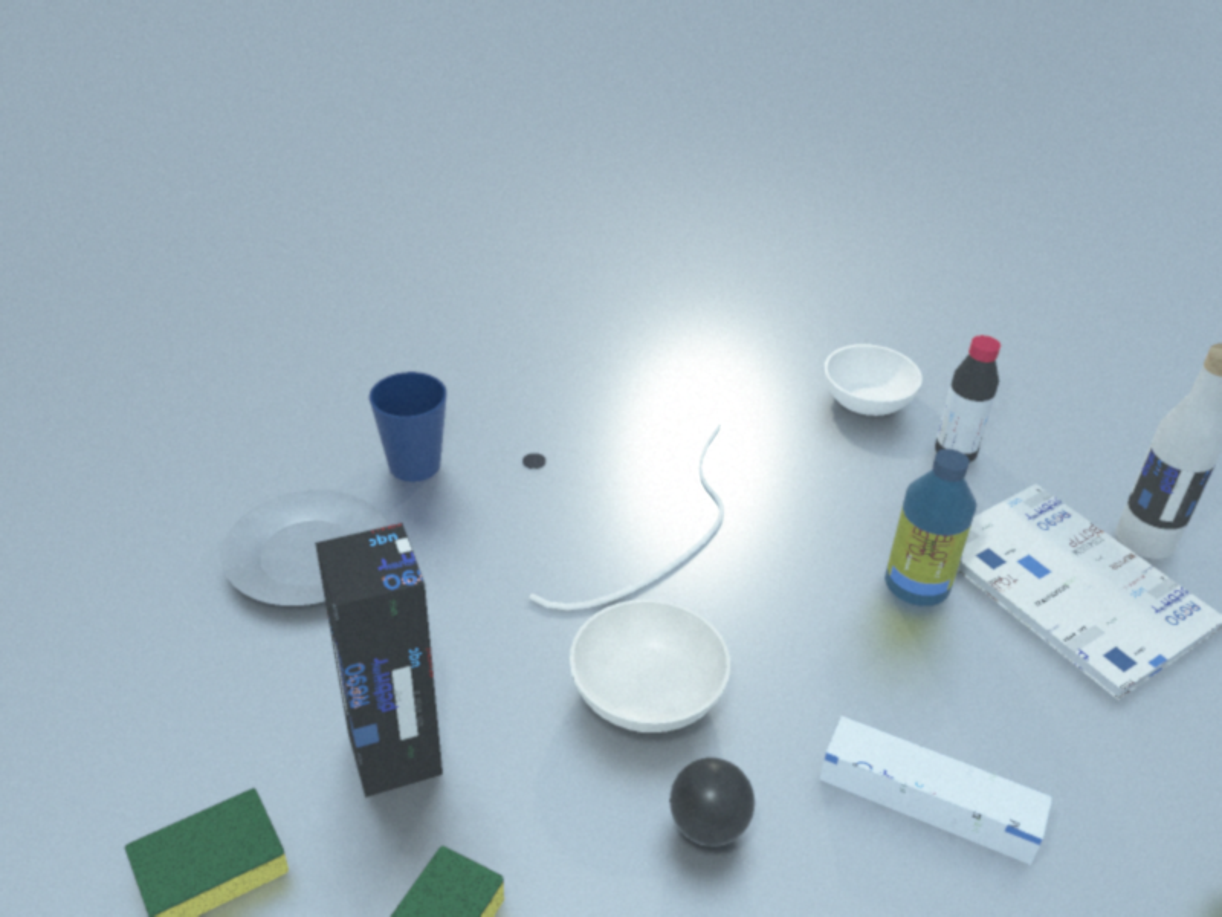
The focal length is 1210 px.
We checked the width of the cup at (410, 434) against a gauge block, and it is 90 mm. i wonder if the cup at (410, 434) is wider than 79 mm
Yes
